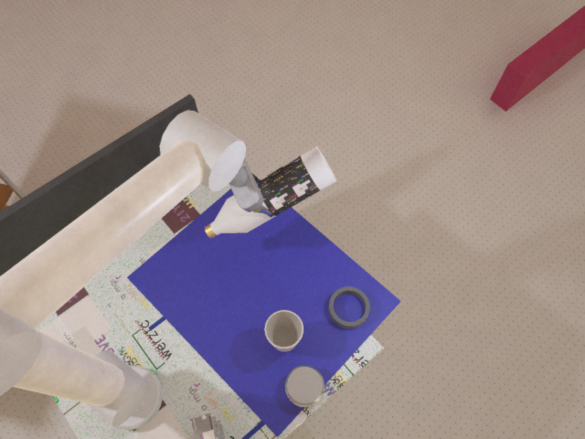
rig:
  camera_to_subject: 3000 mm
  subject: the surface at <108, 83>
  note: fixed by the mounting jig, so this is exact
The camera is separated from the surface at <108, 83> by 3000 mm.
